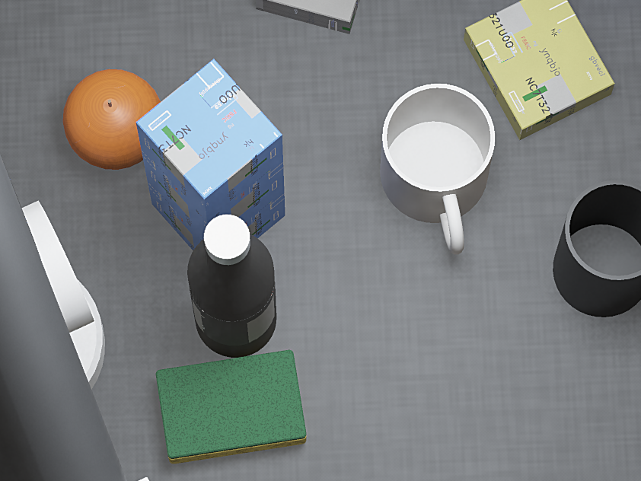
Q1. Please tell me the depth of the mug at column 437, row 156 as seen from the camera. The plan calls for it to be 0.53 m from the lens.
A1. That's 2.22 m.

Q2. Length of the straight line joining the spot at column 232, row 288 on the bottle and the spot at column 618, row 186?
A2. Roughly 0.29 m in a straight line.

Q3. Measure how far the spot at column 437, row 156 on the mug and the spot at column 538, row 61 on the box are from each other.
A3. approx 0.1 m

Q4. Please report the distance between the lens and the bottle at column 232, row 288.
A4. Approximately 2.02 m.

